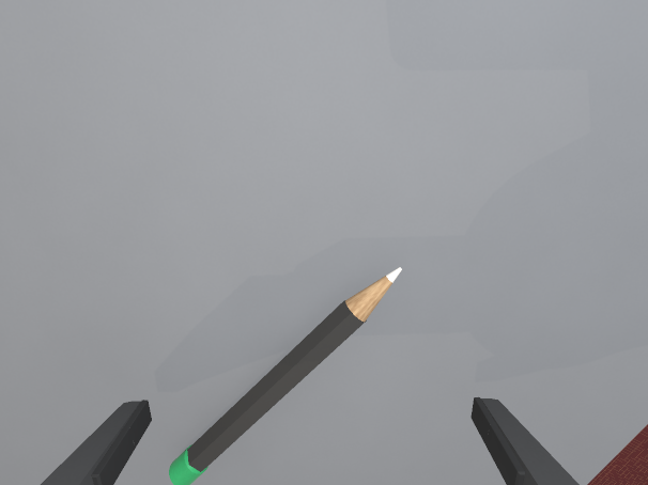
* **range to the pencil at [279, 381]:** 11 cm.
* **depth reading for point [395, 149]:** 10 cm.
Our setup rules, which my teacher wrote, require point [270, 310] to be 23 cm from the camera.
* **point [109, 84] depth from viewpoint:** 9 cm.
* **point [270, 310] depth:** 11 cm.
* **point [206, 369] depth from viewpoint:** 12 cm.
